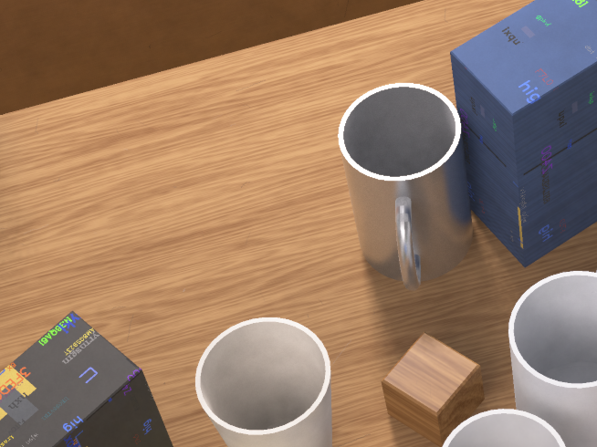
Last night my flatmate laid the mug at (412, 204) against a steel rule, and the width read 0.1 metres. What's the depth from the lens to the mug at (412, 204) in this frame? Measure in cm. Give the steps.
Physical size = 10.0 cm (your figure)
Opposite edges: (351, 197), (465, 174)
Apparent size = √((465 − 351)² + (197 − 174)²) = 116 px
Focal length ≈ 1980 px
Depth = focal length × physical size / apparent size = 1980 × 10.0 / 116 = 170.7 cm
